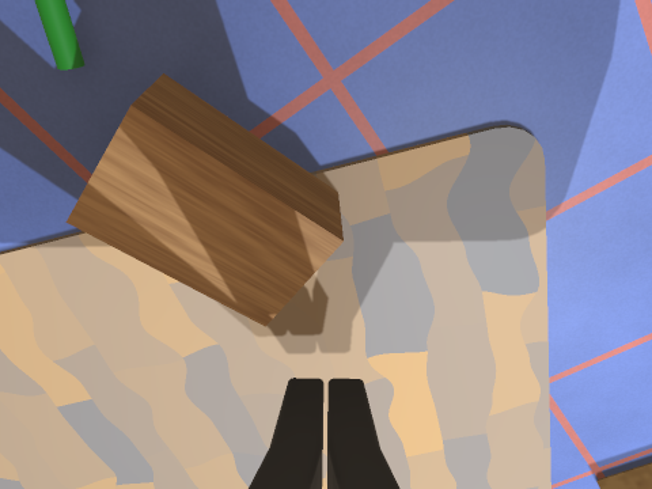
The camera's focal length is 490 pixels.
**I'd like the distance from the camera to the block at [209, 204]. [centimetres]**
9

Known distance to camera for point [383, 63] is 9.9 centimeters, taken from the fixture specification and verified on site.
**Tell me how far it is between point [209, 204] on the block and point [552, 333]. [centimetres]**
10.6

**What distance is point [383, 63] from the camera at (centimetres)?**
9.9

